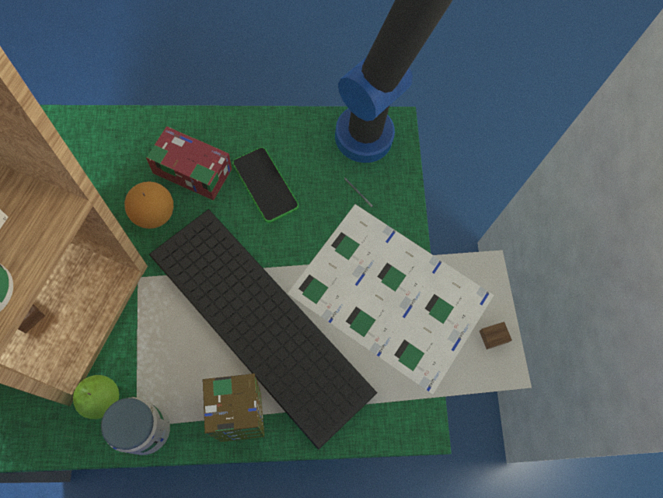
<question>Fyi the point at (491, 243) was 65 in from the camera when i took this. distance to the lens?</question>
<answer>65 in</answer>
